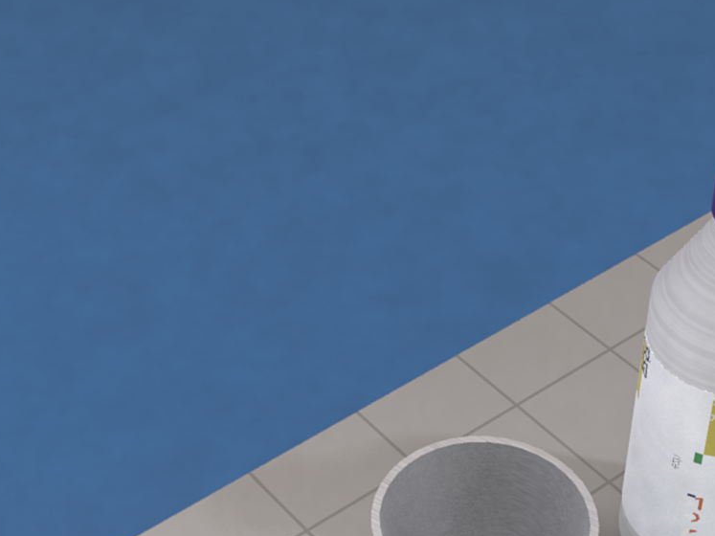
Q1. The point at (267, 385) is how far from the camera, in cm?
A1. 165.1 centimeters

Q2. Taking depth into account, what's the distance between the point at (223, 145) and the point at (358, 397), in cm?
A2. 43.3 centimeters

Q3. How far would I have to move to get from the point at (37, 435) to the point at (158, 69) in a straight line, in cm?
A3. 61.2 centimeters

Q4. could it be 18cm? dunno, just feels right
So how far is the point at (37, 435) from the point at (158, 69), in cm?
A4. 61.2 centimeters

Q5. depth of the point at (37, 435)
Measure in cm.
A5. 160.1 centimeters

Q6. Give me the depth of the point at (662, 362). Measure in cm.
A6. 61.8 centimeters

